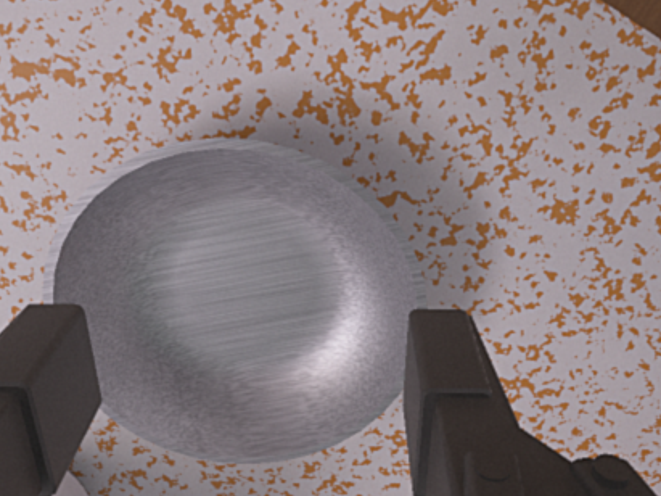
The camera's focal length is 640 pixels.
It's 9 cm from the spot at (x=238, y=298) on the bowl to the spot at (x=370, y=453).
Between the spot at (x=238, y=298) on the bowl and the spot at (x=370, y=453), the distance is 9 cm.
